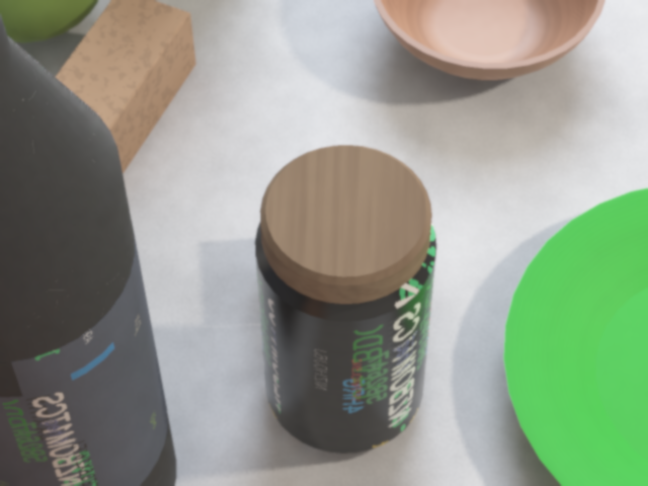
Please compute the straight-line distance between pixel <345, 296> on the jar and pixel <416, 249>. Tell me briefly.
0.027 m
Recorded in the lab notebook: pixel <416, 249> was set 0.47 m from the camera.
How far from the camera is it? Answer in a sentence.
That's 0.47 m.
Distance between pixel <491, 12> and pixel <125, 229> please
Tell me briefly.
0.292 m
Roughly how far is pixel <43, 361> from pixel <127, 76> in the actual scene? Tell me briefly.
0.212 m
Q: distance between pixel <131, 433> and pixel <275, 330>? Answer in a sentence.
It comes to 0.057 m.
